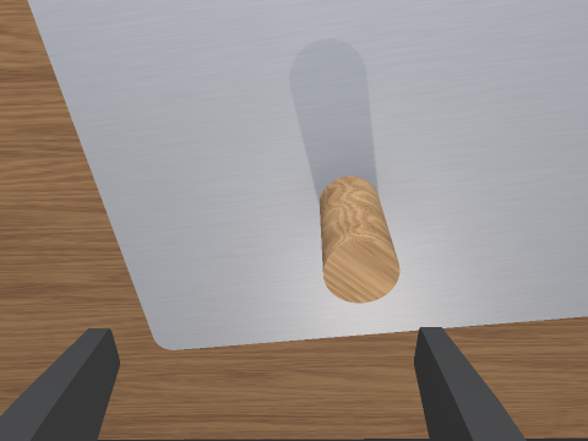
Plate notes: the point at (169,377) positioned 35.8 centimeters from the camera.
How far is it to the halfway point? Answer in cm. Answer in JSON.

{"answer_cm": 17.9}

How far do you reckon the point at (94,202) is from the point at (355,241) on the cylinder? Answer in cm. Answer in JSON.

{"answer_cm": 16.9}

